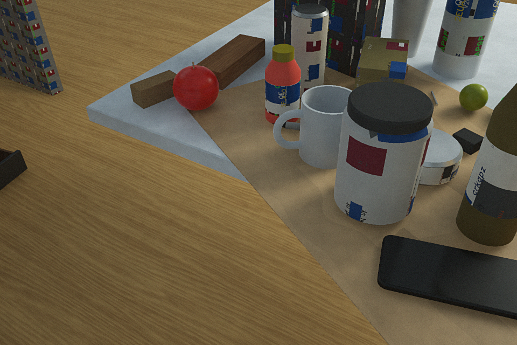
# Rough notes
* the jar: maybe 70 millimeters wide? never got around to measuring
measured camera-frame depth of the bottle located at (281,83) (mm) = 630
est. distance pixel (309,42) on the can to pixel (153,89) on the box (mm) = 246
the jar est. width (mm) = 86
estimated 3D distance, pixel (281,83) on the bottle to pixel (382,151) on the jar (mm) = 228
